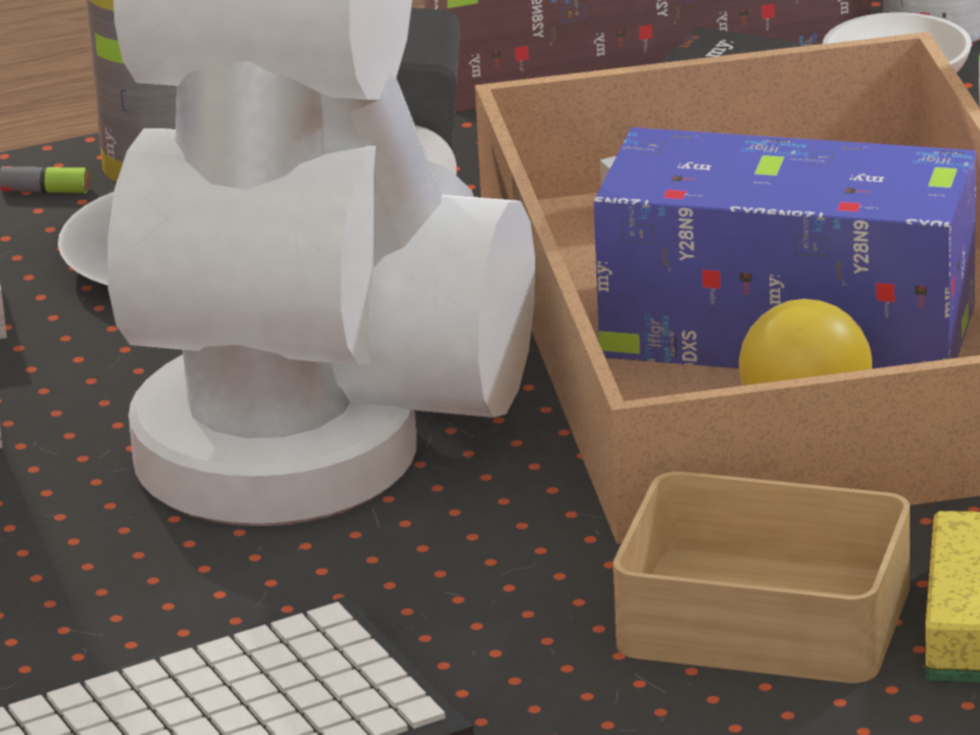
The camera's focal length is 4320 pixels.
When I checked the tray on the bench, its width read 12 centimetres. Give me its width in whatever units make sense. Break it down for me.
True span ≈ 12.0 cm, as given
No estimate is needed, so the answer is 12.0 cm.
